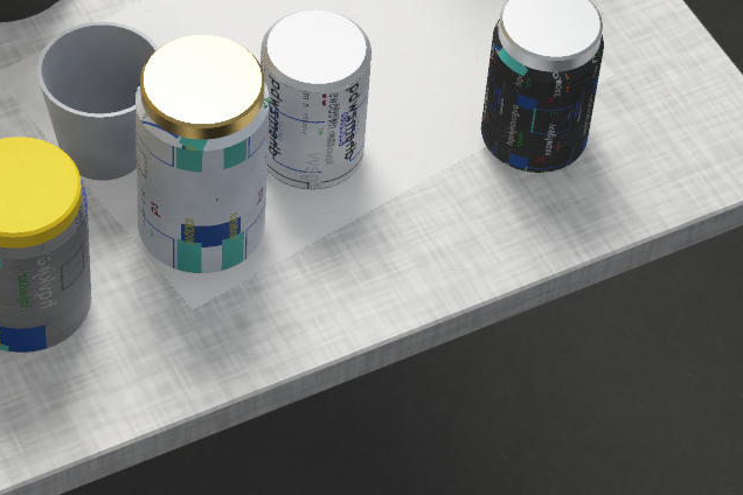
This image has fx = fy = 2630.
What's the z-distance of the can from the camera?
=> Approx. 1.74 m
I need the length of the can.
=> Approx. 0.13 m
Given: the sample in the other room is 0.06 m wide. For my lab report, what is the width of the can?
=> Approx. 0.07 m
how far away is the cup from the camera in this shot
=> Approx. 1.83 m
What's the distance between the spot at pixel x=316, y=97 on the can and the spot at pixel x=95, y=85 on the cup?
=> Approx. 0.18 m
